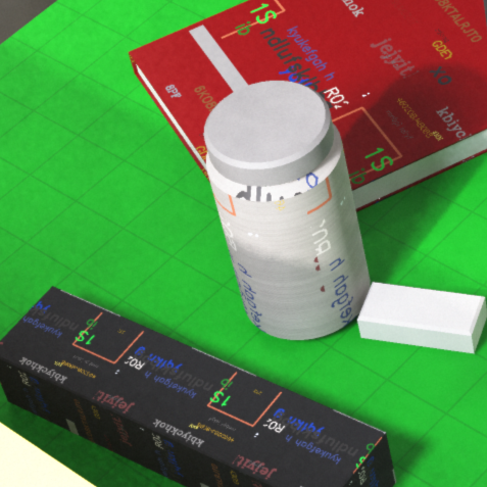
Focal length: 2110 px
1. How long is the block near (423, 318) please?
2.3 in
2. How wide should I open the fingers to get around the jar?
2.4 in
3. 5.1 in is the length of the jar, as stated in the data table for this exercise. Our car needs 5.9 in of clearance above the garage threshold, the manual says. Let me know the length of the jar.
5.1 in
